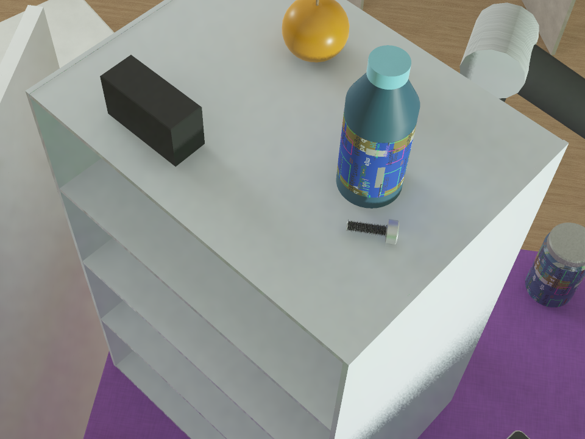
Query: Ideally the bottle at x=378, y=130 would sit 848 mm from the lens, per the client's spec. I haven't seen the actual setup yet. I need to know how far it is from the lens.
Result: 630 mm
